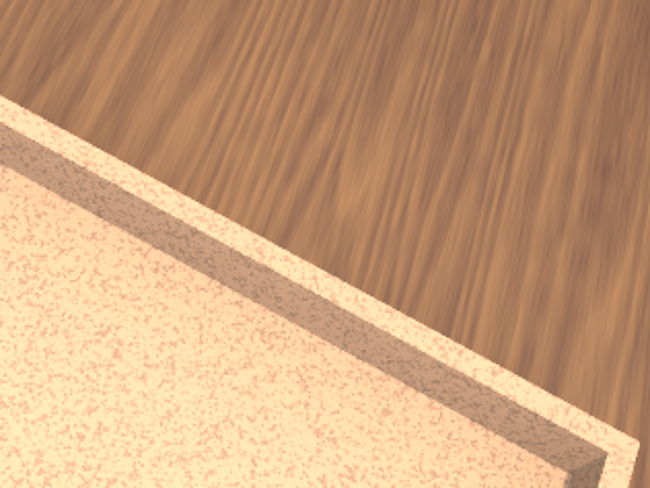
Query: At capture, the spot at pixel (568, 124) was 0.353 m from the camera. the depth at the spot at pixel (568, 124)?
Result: 0.353 m
